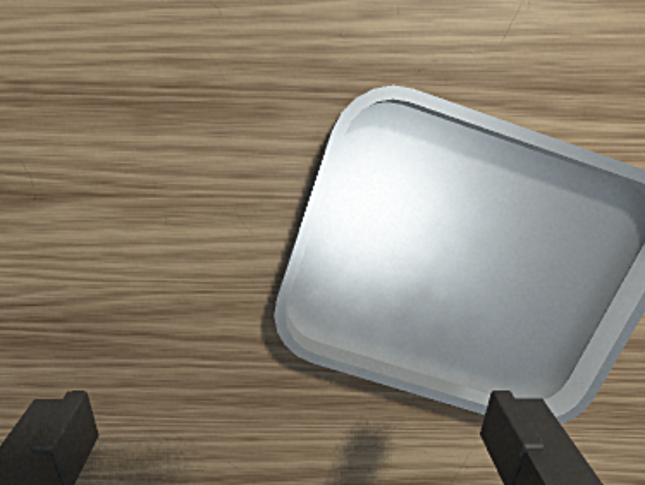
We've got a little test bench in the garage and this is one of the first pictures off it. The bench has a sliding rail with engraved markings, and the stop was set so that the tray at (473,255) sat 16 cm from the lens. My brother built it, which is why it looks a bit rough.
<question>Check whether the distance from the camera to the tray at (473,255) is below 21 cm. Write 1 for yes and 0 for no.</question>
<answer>1</answer>
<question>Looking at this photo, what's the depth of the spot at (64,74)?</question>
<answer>14 cm</answer>
